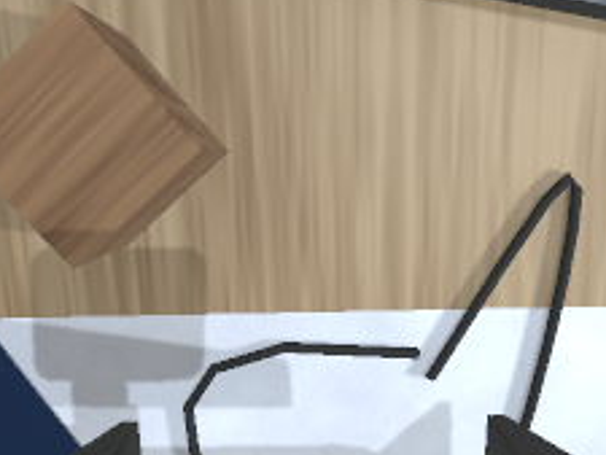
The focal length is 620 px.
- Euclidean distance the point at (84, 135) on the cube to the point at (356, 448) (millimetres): 117
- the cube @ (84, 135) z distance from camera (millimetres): 137
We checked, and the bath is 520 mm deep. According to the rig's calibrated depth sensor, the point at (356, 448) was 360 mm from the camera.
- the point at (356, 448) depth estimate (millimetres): 360
